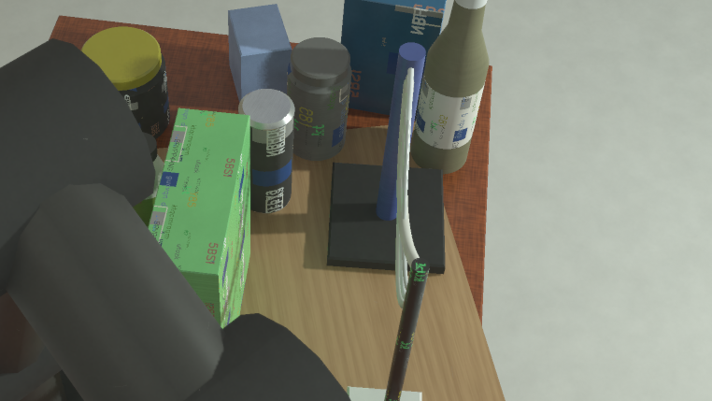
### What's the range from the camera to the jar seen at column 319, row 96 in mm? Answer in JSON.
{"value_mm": 1041}

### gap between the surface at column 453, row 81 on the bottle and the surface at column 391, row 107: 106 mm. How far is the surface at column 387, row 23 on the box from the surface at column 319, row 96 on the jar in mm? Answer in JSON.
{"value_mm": 113}

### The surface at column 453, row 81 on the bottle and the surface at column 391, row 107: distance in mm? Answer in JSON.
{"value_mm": 106}

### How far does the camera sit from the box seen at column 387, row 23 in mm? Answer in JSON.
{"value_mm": 1141}

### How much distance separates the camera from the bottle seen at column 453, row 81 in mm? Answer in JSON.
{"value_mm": 1084}

